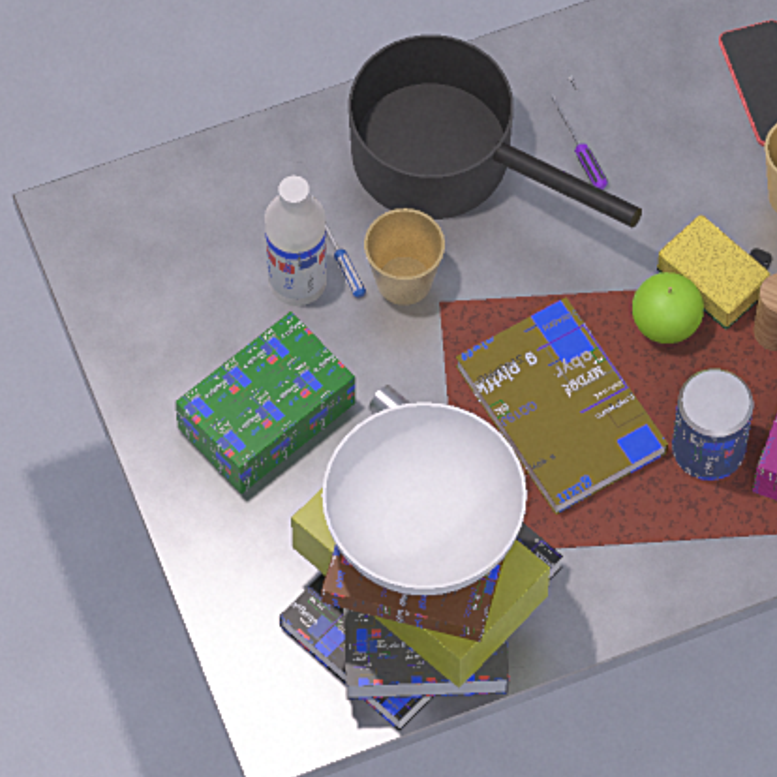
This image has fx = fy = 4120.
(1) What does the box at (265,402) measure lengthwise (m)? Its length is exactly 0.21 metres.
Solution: 0.21
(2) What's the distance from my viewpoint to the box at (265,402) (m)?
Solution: 5.35
